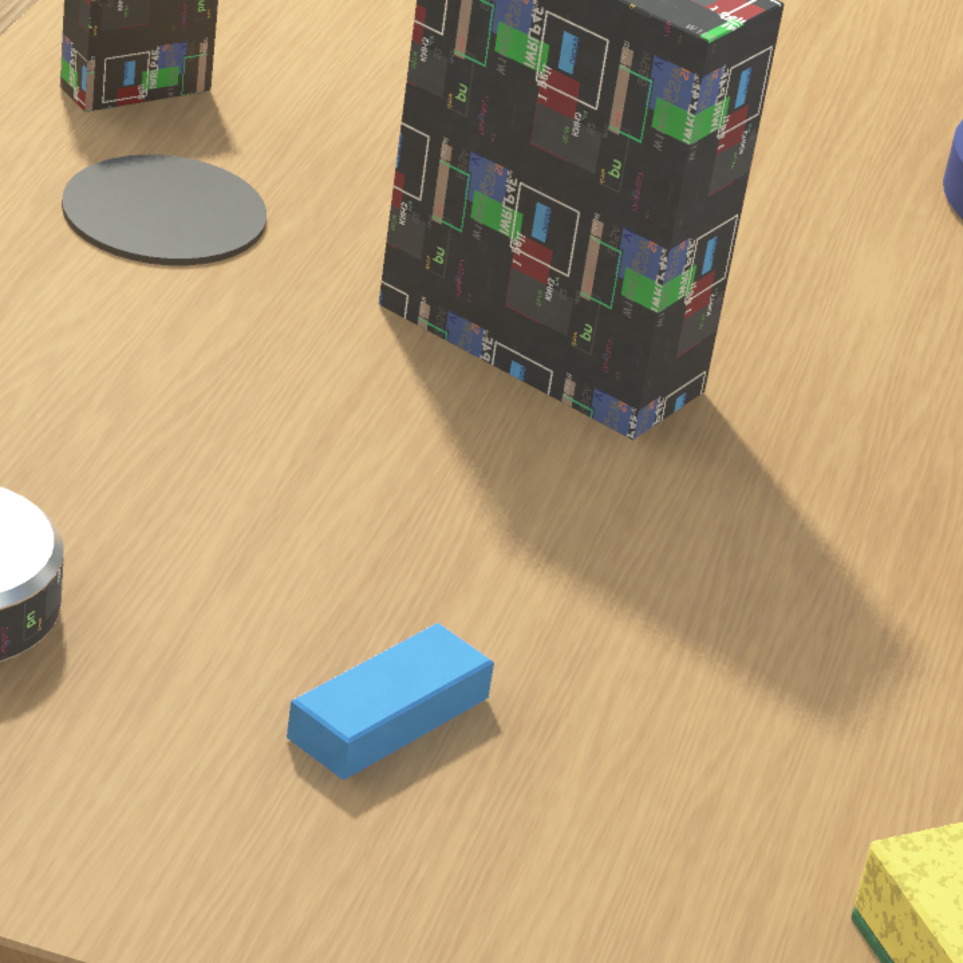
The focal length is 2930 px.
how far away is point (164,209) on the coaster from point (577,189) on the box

Roughly 241 mm.

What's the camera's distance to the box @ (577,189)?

About 1289 mm from the camera.

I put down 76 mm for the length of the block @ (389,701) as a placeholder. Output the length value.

81 mm end to end.

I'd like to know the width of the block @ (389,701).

Maybe 36 mm.

